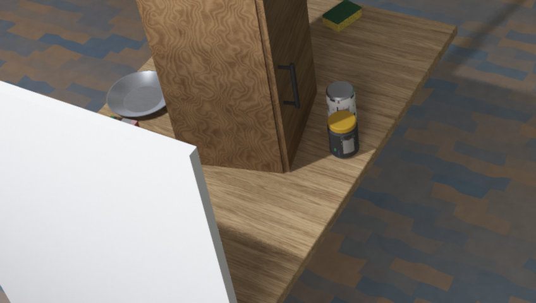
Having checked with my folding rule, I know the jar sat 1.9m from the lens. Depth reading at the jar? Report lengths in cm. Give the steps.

Depth = 190.0 cm (from the question)
No estimate is needed, so the answer is 190.0 cm.
